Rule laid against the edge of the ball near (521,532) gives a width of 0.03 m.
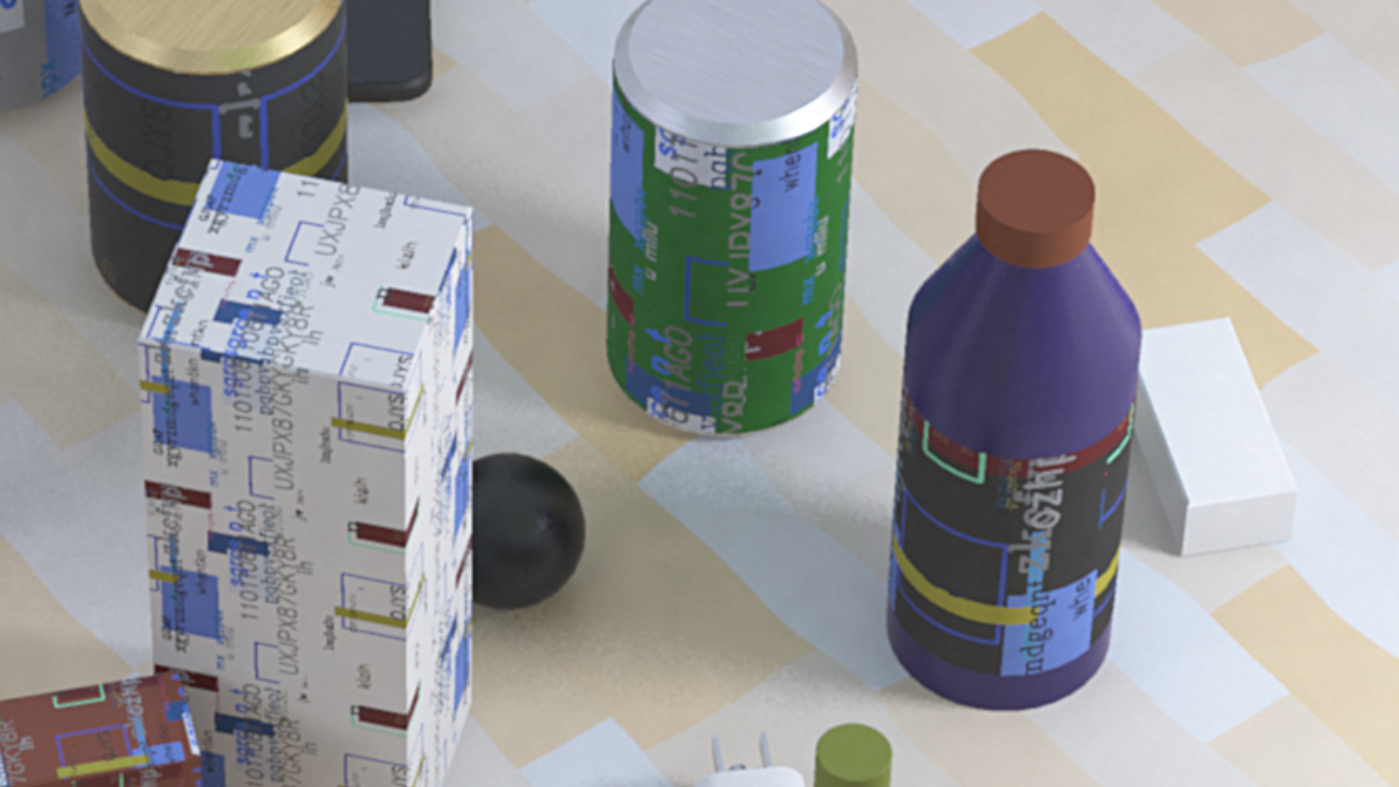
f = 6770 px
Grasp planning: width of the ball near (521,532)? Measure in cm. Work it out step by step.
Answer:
Actual size: about 3.0 cm, as given
There's nothing to calculate: the width is 3.0 cm.
